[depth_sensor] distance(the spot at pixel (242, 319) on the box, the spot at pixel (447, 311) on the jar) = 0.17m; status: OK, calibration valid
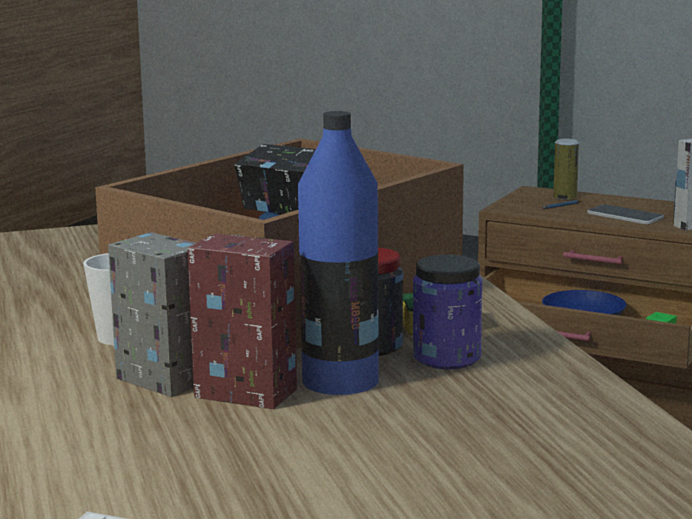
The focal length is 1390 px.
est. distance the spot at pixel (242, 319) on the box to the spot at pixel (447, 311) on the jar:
0.17m
